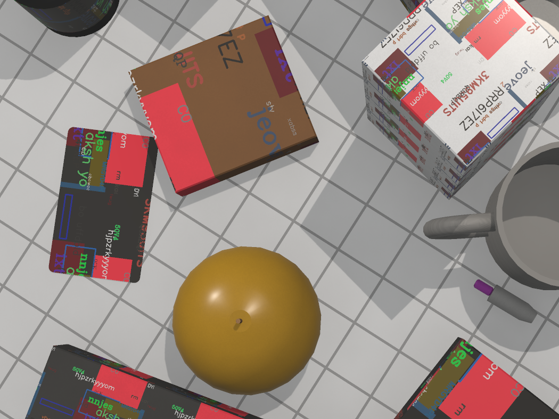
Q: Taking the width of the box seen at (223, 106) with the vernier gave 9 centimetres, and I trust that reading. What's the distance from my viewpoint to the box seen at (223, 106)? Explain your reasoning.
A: Actual span = 9.0 cm, as given
Edge pixels: (153, 134), (293, 78)
Span in pixels = sqrt((293 - 153)^2 + (134 - 78)^2) = 151 px
Focal length ≈ 1450 px
Distance from the camera = focal length * actual span / span in pixels = 1450 * 9.0 / 151 = 86.4 cm
